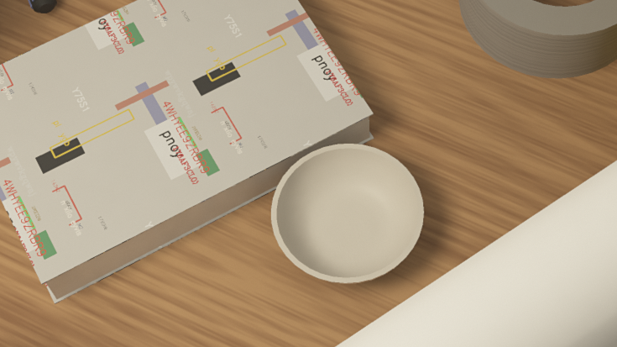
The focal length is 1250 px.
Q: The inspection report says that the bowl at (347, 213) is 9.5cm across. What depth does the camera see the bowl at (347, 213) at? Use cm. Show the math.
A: True size = 9.5 cm, as given
Edge pixels: (295, 264), (398, 161)
Size in pixels = sqrt((398 - 295)**2 + (264 - 161)**2) = 146 px
Distance = focal length * true size / size in pixels = 1250 * 9.5 / 146 = 81.3 cm
